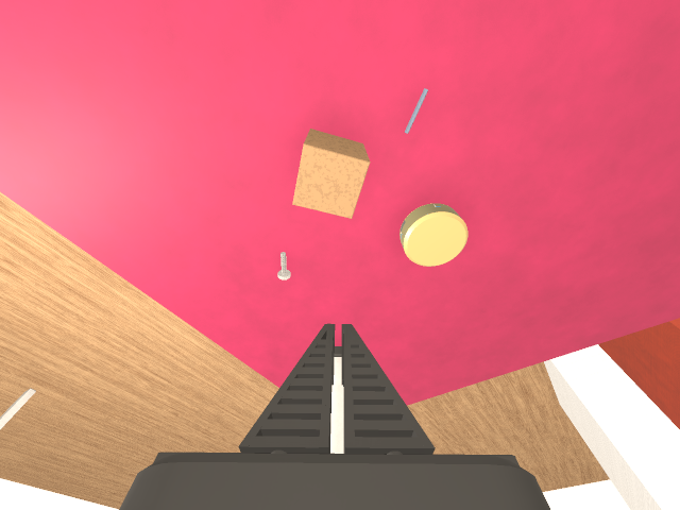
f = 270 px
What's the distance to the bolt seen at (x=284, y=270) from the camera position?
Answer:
Approximately 410mm.
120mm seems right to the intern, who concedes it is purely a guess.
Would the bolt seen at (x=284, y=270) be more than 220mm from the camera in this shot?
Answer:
Yes.
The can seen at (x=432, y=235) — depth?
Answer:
Approximately 354mm.
